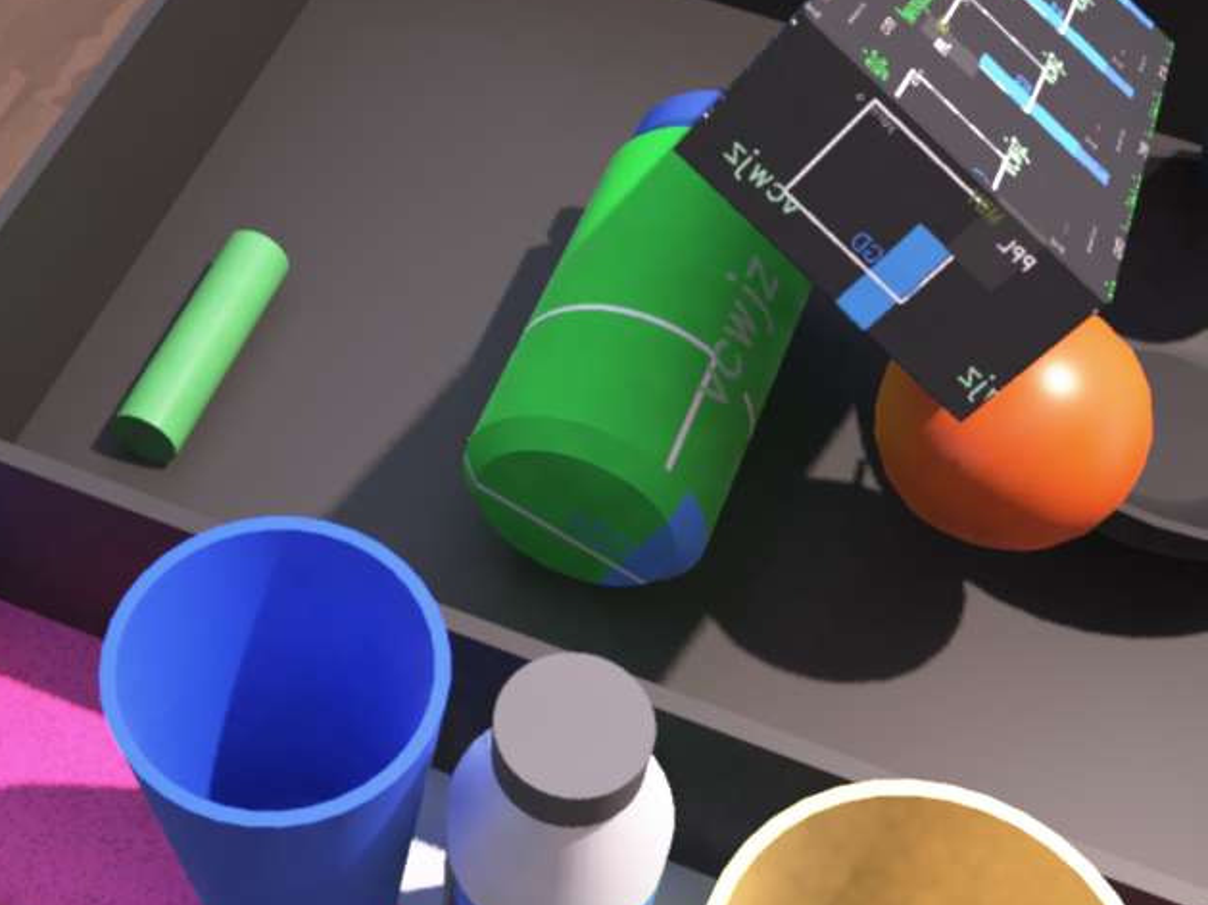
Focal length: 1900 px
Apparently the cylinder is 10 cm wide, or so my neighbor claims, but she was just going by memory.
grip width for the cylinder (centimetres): 1.8
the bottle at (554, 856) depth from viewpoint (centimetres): 36
